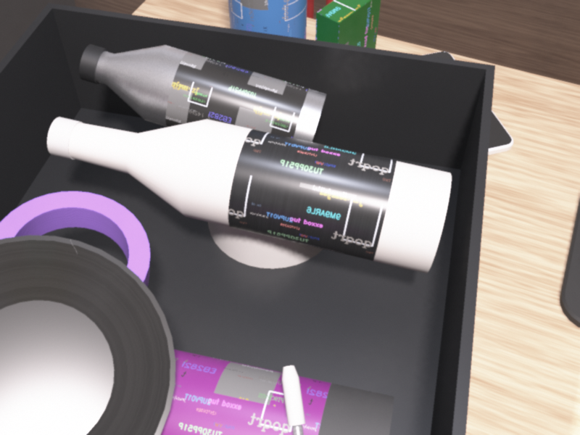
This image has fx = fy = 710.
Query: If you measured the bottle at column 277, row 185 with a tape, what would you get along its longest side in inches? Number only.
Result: 11.9
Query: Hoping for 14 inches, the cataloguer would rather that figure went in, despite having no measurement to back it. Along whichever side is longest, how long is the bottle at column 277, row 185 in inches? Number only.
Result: 11.9
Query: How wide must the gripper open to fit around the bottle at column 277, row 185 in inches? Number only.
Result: 2.9
